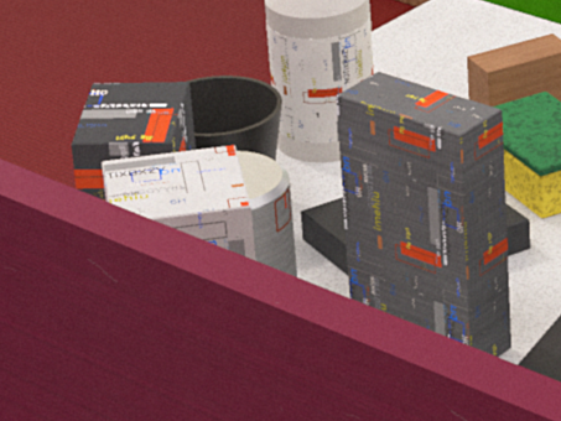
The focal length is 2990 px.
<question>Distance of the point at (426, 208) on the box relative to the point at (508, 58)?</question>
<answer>32.8 cm.</answer>
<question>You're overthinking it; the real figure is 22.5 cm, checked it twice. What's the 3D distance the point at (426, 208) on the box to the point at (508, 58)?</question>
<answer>22.5 cm.</answer>
